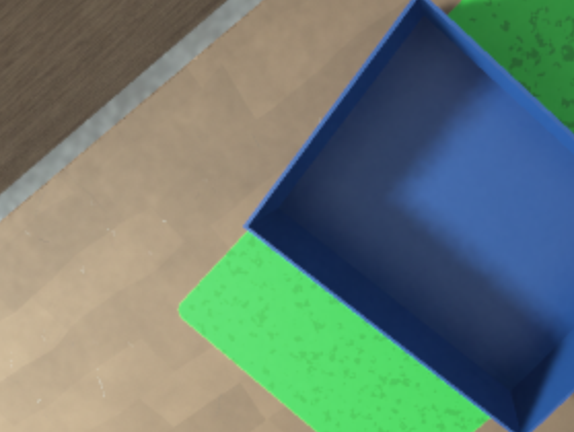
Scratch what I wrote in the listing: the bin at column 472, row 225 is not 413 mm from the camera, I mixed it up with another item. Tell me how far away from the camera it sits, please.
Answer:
approx. 420 mm
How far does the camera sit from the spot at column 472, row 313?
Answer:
approx. 433 mm
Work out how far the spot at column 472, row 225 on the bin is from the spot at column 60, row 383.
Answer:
approx. 400 mm
